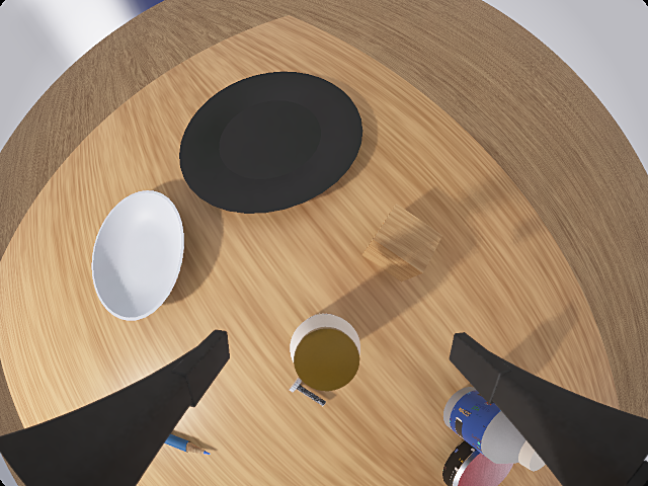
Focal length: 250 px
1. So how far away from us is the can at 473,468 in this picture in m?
0.143 m
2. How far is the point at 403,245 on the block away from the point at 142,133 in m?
0.39 m
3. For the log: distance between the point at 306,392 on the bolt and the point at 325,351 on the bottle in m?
0.123 m
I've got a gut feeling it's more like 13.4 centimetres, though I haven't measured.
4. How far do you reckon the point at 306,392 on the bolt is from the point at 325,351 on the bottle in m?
0.123 m
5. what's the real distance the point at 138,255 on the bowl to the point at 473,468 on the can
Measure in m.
0.426 m
